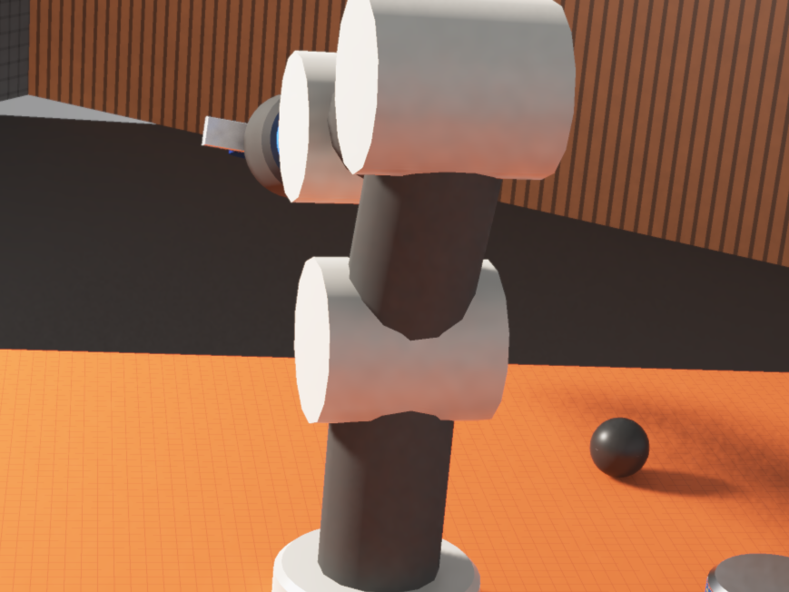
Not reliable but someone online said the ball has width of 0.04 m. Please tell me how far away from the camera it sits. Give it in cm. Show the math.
Physical span: about 4.2 cm
Edge pixels: (589, 447), (649, 447)
Span in the image = 649 - 589 = 60 px
Focal length: about 1890 px
Depth = focal length * physical span / span in the image = 1890 * 4.2 / 60 = 132.3 cm
